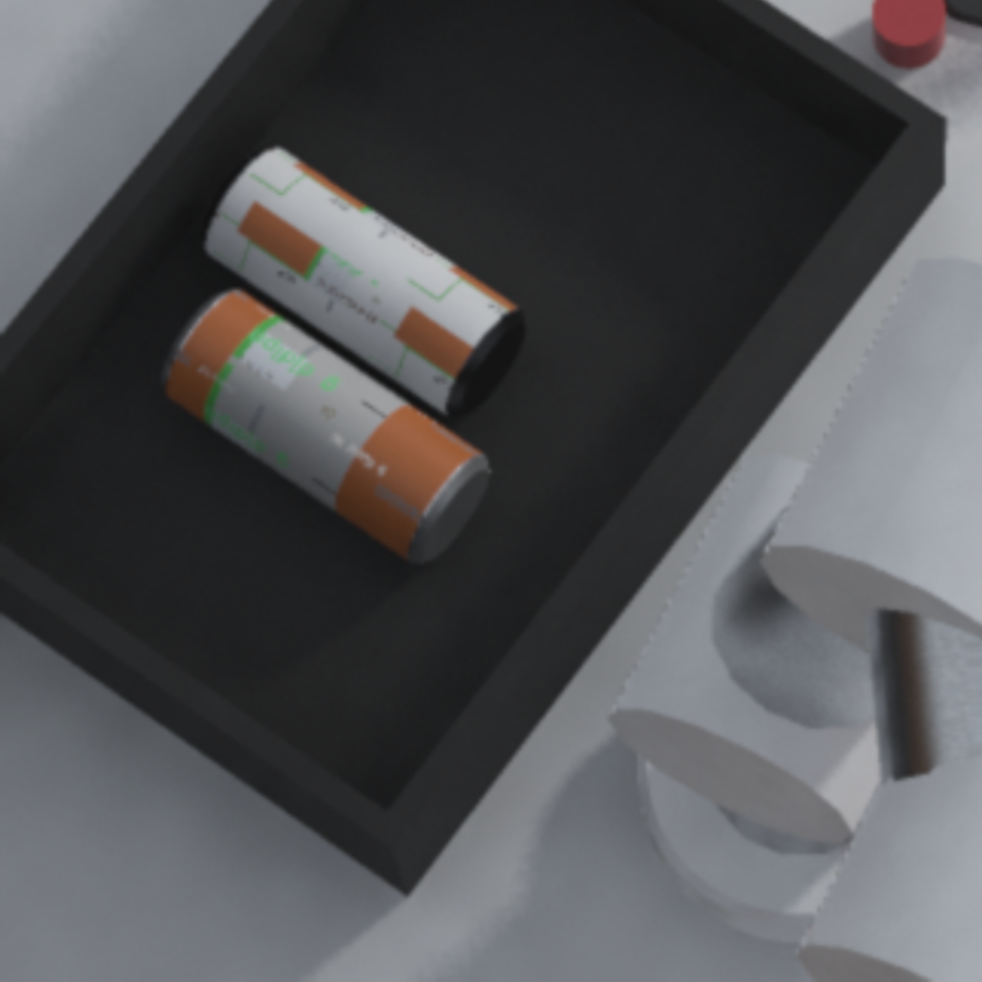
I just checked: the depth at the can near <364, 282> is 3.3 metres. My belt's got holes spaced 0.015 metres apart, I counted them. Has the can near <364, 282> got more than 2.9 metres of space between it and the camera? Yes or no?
Yes
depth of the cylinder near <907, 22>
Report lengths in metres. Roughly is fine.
3.4
